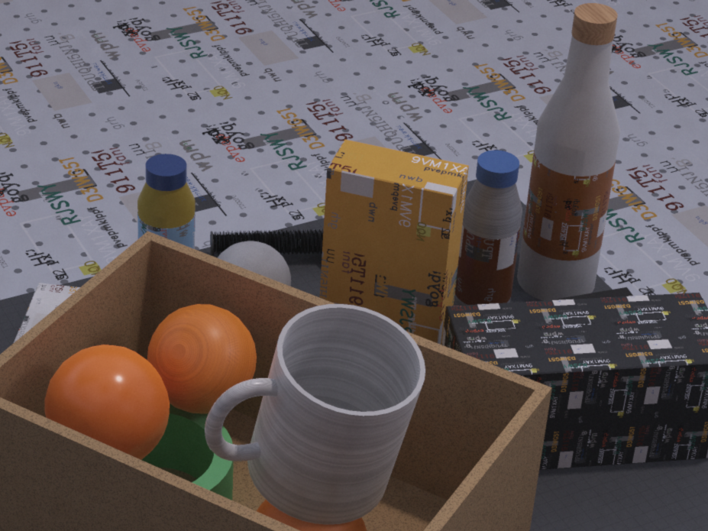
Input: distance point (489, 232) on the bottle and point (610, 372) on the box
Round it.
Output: 7 inches
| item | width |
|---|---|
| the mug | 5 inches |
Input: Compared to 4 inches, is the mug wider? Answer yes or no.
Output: Yes
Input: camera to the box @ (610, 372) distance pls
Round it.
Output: 47 inches
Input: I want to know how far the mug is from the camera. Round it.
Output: 41 inches
